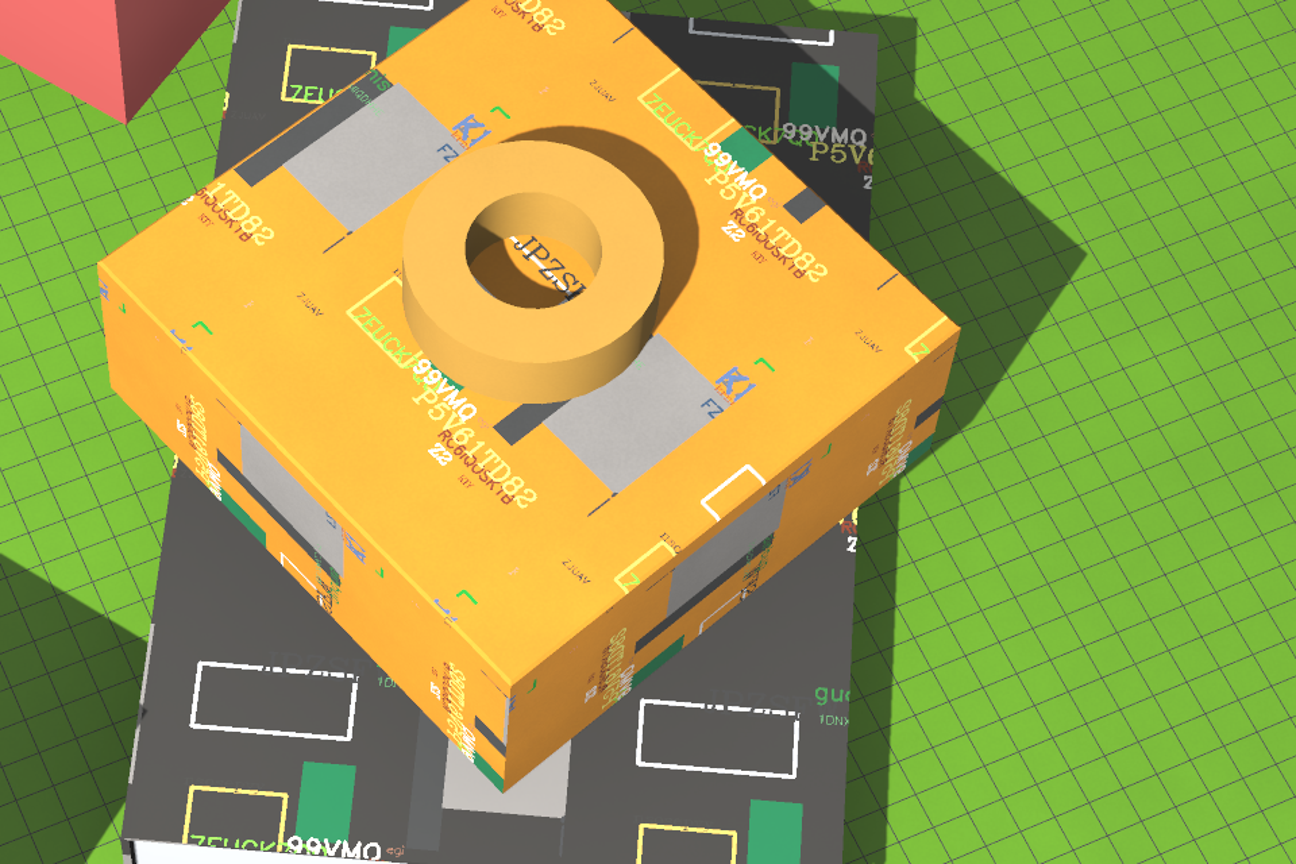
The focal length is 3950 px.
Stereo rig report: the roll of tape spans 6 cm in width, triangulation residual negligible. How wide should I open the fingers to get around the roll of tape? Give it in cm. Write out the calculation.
Physical span ≈ 6.0 cm, as given
There's nothing to calculate: the width is 6.0 cm.
